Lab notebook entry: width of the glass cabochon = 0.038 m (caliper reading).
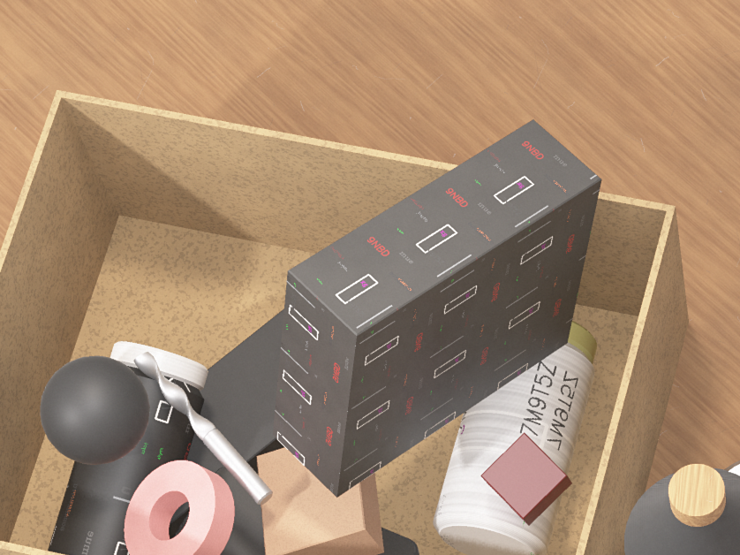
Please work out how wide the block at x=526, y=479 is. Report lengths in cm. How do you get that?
Depth ≈ 186.5 cm
Endpoints: (502, 454), (550, 503)
Size in pixels = √((550 - 502)² + (503 - 454)²) = 69 px
Focal length ≈ 3070 px
True size = depth · size in pixels / focal length = 186.5 · 69 / 3070 = 4.2 cm
